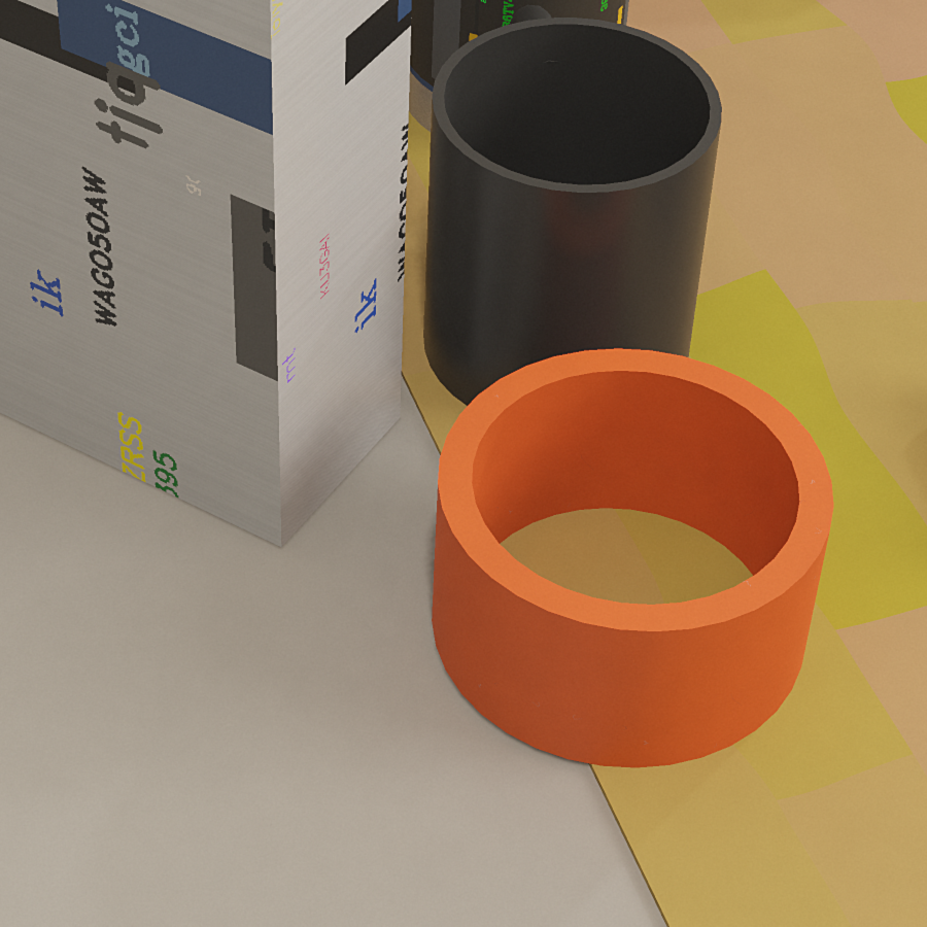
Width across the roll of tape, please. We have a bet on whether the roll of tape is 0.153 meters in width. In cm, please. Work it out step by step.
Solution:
Distance from the camera ~ 56.4 cm
Opposite edges: (436, 519), (815, 595)
Apparent size = sqrt((815 - 436)**2 + (595 - 519)**2) = 387 px
Focal length ~ 2470 px
True size = distance from the camera * apparent size / focal length = 56.4 * 387 / 2470 = 8.8 cm
